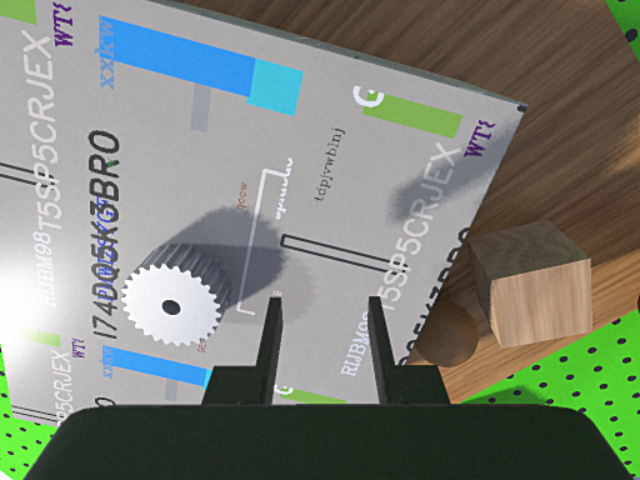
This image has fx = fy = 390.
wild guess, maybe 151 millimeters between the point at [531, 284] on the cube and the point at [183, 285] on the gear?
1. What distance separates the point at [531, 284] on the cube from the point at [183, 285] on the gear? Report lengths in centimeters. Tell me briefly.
Roughly 17.5 cm.
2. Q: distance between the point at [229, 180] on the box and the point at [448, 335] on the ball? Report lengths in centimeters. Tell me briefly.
Just about 16.3 cm.
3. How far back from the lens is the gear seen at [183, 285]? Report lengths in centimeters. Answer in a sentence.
The depth is 16.1 cm.
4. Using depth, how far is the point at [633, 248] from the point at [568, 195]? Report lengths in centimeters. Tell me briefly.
Around 6 cm, point to point.
